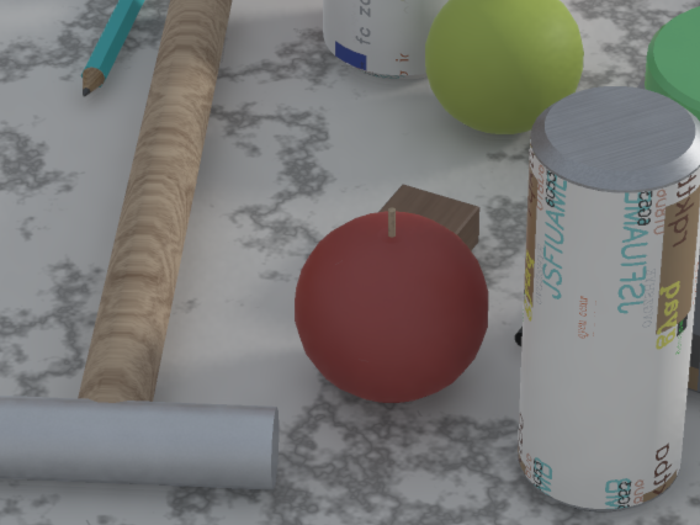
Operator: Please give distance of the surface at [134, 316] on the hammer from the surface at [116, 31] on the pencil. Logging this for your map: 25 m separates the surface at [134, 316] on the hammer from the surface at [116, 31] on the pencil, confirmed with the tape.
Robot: 25 m can't be right. It looks like about 0.205 m.
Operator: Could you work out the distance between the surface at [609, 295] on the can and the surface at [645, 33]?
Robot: I get 0.306 m.
